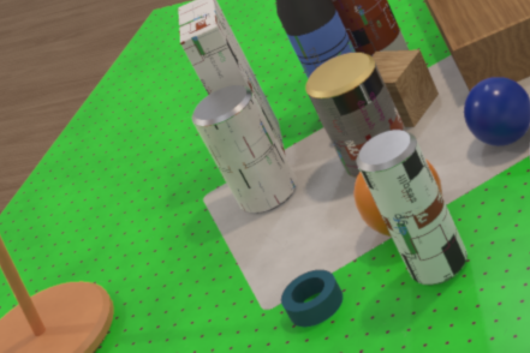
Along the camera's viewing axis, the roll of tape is 40 in out.
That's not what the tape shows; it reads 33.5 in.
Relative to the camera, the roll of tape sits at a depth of 33.5 in.
